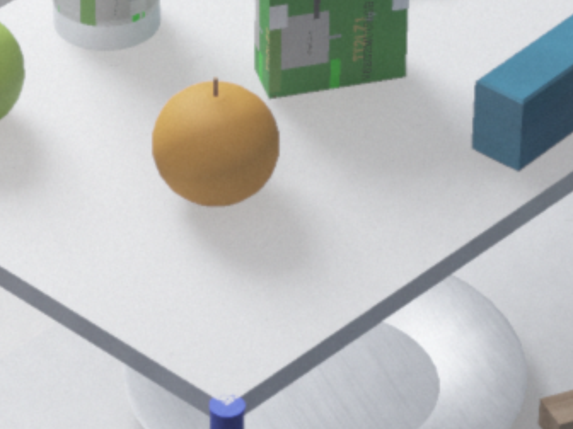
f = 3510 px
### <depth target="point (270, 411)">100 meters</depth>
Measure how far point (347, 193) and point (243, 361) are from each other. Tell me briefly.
Estimated: 0.14 meters.

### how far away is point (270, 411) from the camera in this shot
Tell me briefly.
It looks closer to 1.91 meters, so I'd double-check that 100 meters.

